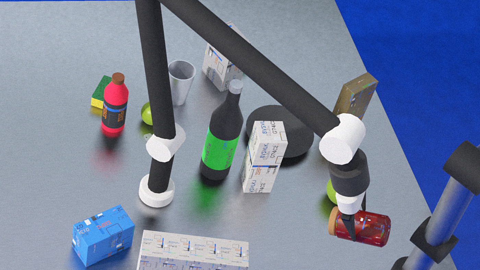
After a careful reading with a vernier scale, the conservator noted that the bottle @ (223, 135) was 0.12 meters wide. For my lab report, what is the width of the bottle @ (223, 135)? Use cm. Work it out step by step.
Physical size ≈ 12.0 cm (from the question)
There's nothing to calculate: the width is 12.0 cm.
